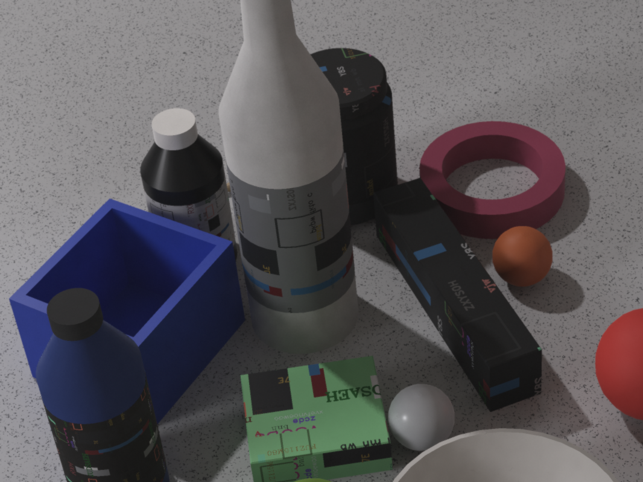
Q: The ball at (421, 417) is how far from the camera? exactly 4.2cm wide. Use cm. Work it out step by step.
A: True size = 4.2 cm (your figure)
Edge pixels: (391, 431), (450, 401)
Size in the image = sqrt((450 - 391)^2 + (431 - 401)^2) = 66 px
Focal length ≈ 1580 px
Distance = focal length * true size / size in the image = 1580 * 4.2 / 66 = 100.5 cm
